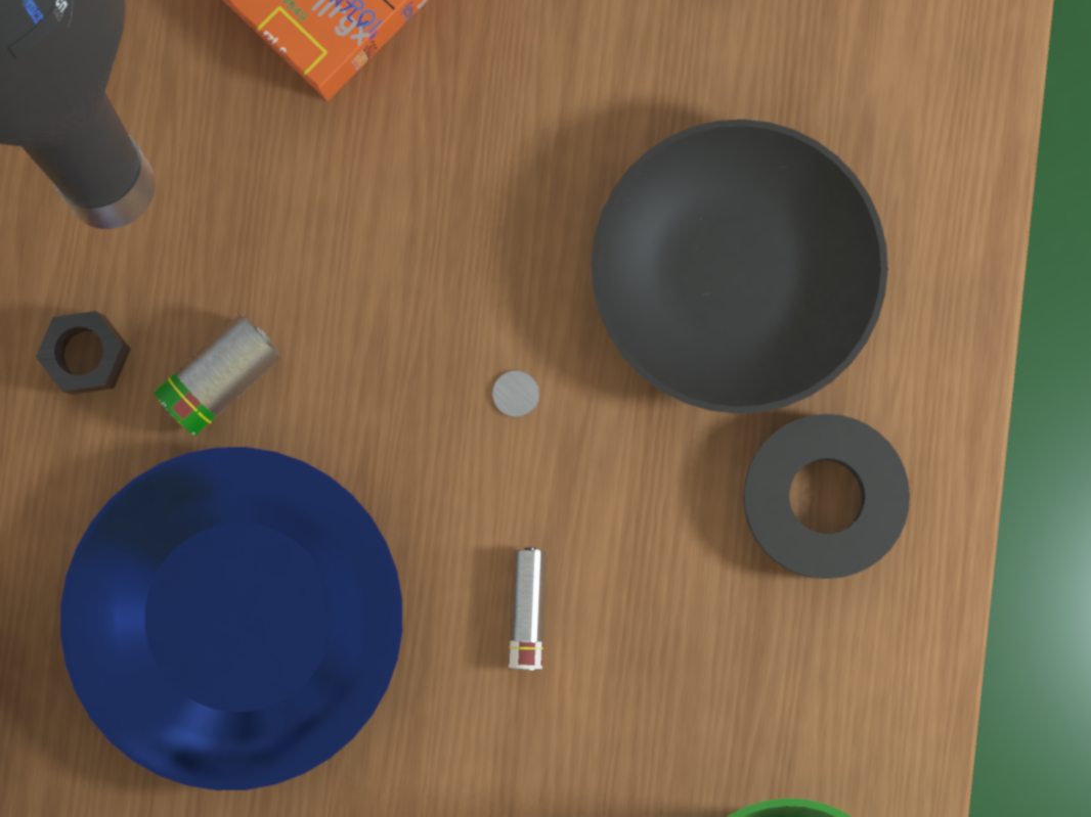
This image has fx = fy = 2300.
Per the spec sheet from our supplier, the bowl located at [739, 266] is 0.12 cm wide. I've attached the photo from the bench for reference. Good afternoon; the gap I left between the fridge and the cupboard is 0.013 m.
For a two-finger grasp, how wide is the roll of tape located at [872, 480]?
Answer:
0.07 m
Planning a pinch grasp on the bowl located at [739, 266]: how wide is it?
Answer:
It looks closer to 0.125 m, so I'd double-check that 0.12 cm.
